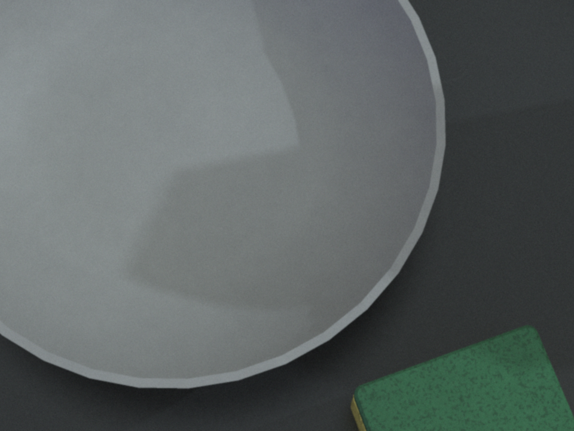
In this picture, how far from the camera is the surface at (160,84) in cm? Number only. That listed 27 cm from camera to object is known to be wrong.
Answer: 49
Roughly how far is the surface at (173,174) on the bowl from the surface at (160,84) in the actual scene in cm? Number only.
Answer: 4
